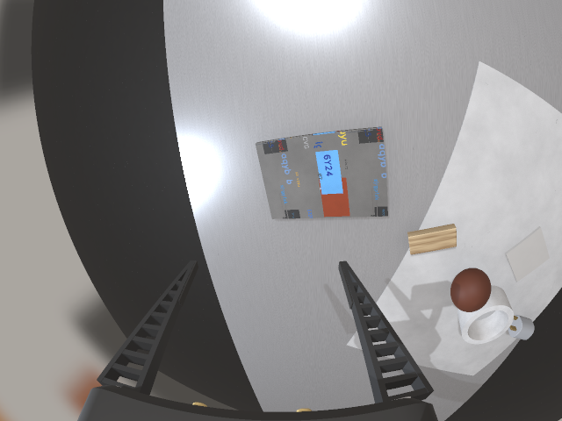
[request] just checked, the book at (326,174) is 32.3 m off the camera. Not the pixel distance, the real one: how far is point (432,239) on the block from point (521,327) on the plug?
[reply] roughly 28.2cm
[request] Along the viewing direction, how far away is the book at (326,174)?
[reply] That 32.3 m doesn't fit this picture. I'd estimate 32.3cm.
